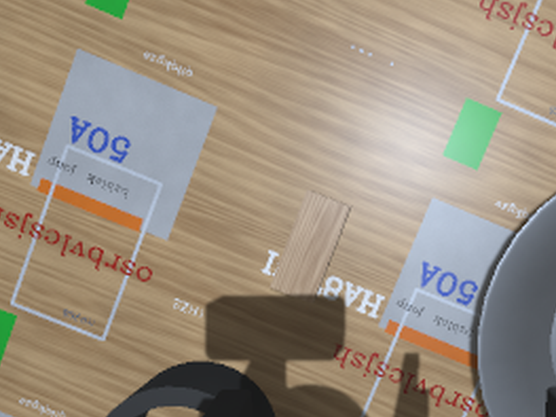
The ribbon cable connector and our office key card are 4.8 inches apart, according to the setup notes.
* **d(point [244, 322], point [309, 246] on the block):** 2.7 inches
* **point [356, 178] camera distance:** 12.8 inches
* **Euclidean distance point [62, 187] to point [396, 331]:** 8.9 inches
